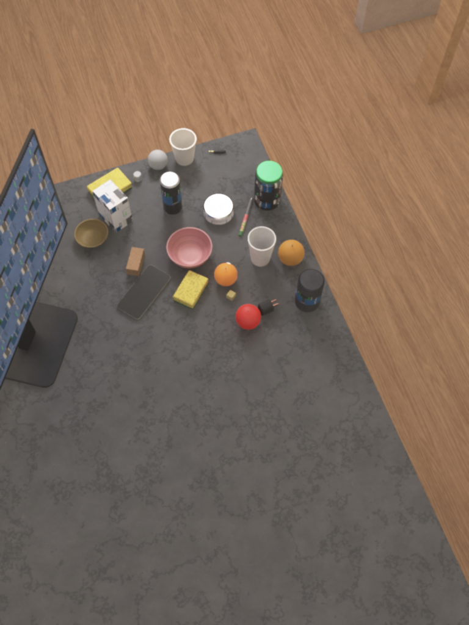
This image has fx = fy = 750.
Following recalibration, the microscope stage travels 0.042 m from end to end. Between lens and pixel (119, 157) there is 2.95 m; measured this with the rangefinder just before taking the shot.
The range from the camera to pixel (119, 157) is 2.95 m.
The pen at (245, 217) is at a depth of 2.06 m.
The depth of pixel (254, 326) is 1.89 m.
